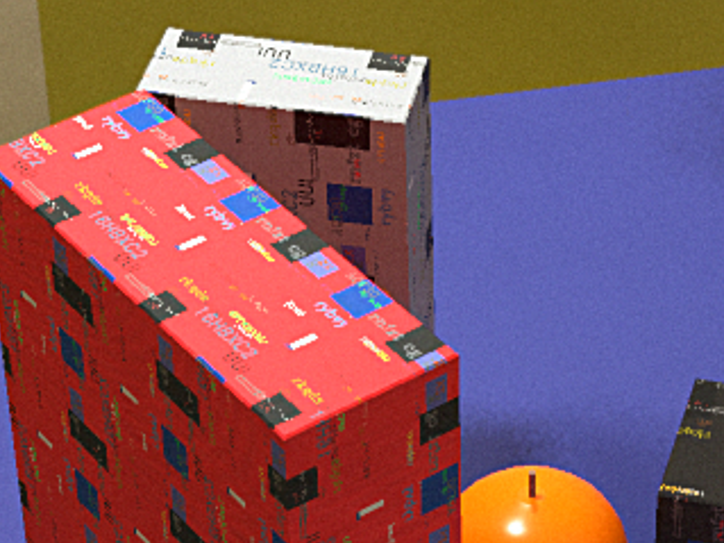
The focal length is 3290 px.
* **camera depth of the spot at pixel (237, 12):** 2791 mm.
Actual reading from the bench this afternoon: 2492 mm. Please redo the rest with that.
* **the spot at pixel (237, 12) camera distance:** 2492 mm.
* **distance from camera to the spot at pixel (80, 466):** 913 mm.
